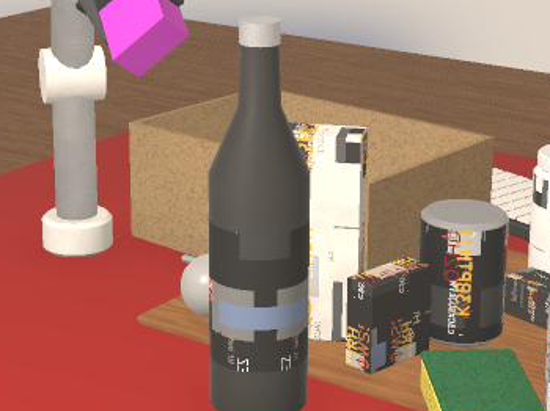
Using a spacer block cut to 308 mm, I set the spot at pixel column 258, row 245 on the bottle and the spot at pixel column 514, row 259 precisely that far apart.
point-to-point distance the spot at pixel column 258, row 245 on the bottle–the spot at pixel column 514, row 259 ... 308 mm
